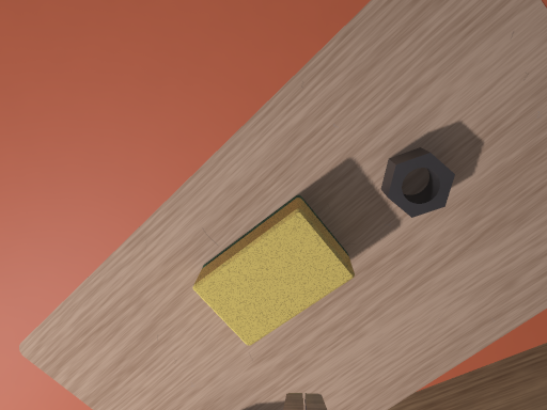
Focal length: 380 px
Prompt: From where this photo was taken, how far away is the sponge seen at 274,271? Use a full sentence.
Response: Measured from the camera, the sponge seen at 274,271 is 25.6 centimetres away.

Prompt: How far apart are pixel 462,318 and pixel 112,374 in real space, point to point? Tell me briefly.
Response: Straight-line distance, pixel 462,318 to pixel 112,374: 29.6 centimetres.

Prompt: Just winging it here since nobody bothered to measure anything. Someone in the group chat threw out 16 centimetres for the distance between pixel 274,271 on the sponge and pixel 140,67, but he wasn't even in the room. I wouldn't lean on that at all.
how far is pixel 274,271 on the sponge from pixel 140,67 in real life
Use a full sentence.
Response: Between pixel 274,271 on the sponge and pixel 140,67, the distance is 16.2 centimetres.

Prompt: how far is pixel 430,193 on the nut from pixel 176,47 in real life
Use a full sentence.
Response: Taking depth into account, pixel 430,193 on the nut and pixel 176,47 are 19.3 centimetres apart.

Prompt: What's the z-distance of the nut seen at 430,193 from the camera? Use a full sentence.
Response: The range from the camera to the nut seen at 430,193 is 25.7 centimetres.

